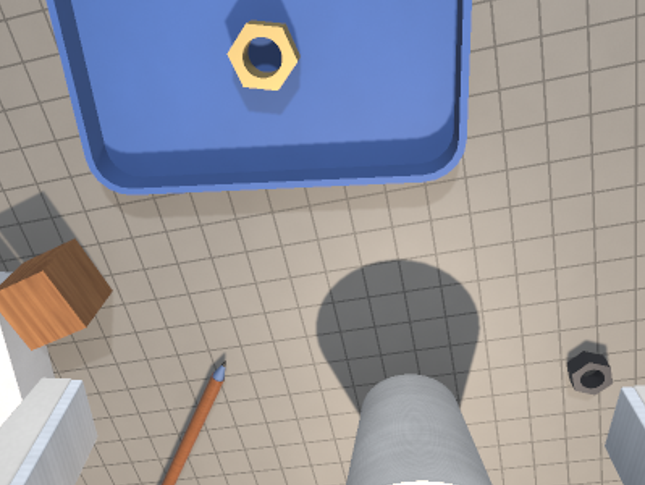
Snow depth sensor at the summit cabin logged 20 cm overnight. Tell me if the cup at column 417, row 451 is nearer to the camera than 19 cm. No.
